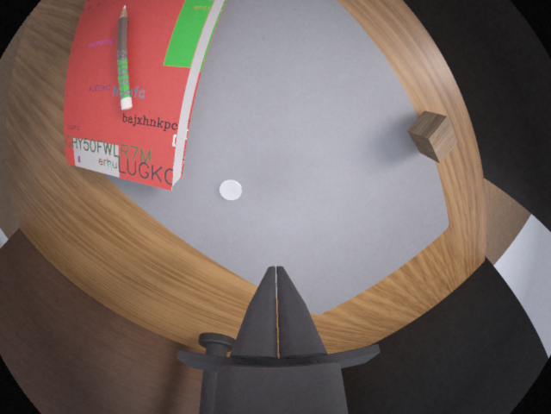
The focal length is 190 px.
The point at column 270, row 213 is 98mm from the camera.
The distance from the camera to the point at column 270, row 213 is 98mm.
